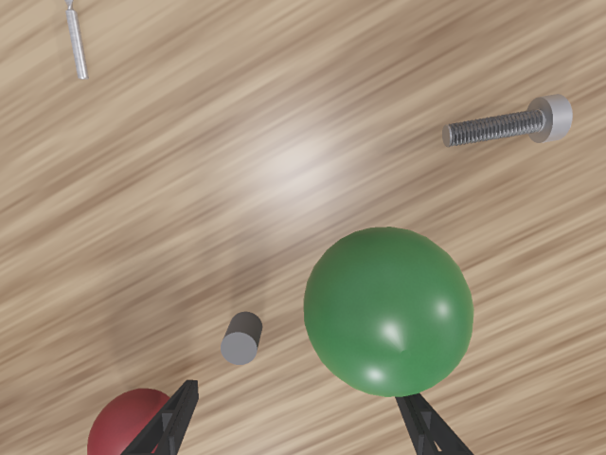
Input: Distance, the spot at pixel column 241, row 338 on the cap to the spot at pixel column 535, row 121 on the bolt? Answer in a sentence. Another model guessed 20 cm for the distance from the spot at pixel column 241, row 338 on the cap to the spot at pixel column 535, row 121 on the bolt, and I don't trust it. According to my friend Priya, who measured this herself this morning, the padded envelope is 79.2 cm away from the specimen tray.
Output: The distance from the spot at pixel column 241, row 338 on the cap to the spot at pixel column 535, row 121 on the bolt is 15.8 cm.
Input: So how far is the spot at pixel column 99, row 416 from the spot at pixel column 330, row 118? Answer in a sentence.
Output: The straight-line distance between the spot at pixel column 99, row 416 and the spot at pixel column 330, row 118 is 17.6 cm.
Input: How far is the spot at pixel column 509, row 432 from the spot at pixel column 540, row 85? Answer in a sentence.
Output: As the crow flies, the spot at pixel column 509, row 432 to the spot at pixel column 540, row 85 is 18.2 cm.
